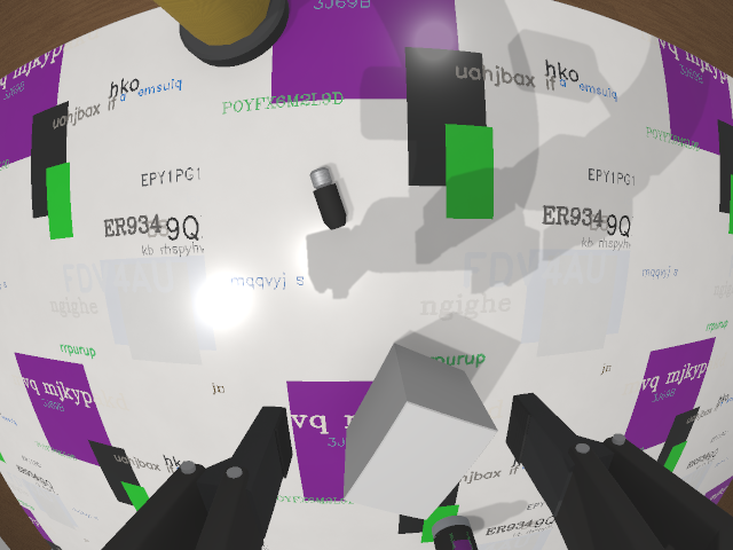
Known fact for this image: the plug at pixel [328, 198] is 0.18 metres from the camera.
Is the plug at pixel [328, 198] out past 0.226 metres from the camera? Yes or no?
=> No.
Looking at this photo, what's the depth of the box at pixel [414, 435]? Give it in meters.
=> It's 0.151 metres away.
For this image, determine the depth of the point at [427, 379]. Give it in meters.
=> That's 0.179 metres.
